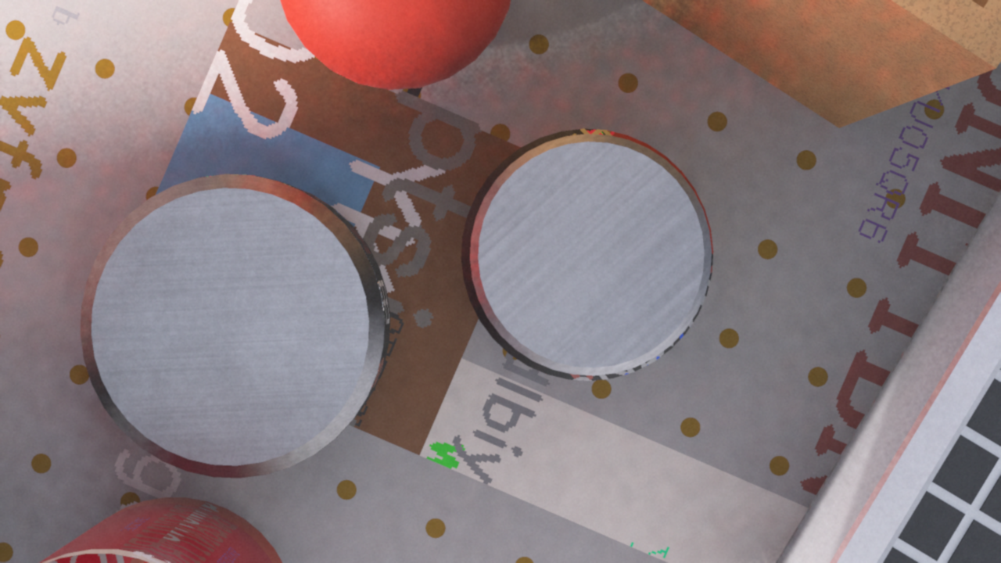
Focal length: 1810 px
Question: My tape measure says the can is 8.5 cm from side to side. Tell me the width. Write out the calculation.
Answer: Actual span = 8.5 cm (from the question)
No estimate is needed, so the answer is 8.5 cm.
